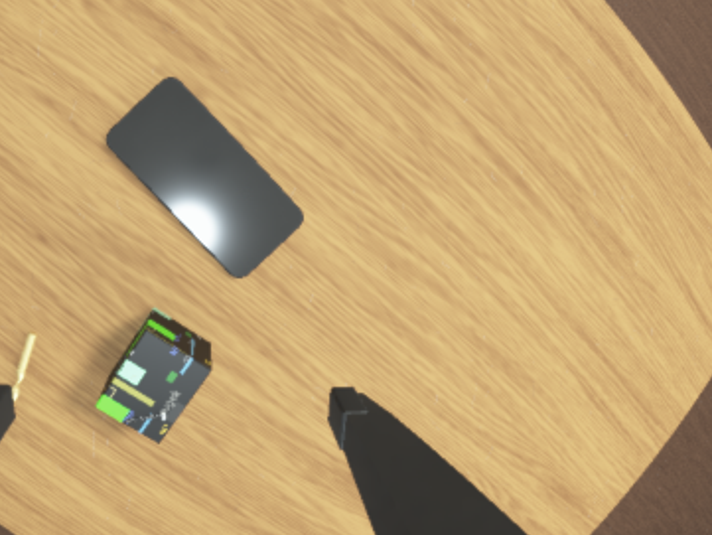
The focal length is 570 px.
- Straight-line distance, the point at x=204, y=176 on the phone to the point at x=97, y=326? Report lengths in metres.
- 0.142m.
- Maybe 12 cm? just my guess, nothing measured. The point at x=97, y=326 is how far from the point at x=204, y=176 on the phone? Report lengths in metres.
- 0.142m.
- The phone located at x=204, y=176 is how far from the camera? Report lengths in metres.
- 0.395m.
